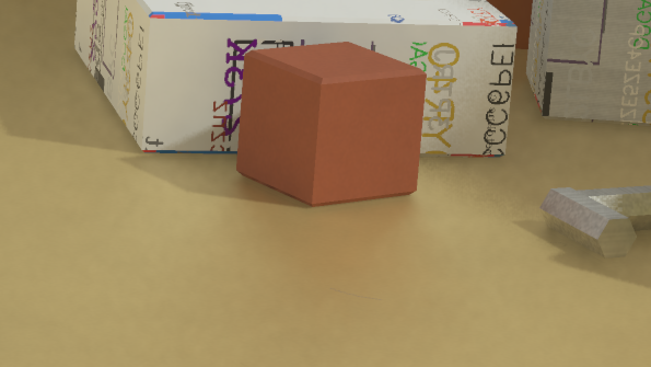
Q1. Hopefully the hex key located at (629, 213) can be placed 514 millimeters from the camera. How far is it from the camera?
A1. 572 millimeters

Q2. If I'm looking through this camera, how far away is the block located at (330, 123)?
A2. 571 millimeters

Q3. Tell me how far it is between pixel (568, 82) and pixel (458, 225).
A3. 88 millimeters

